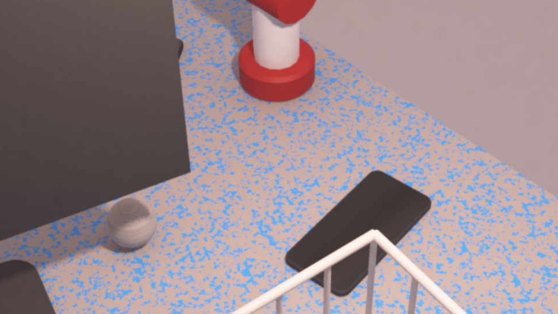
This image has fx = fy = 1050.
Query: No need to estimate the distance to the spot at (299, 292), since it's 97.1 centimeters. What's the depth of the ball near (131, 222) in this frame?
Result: 97.8 centimeters from the camera.
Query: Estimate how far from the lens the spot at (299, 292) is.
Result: I'll go with the given 97.1 centimeters.
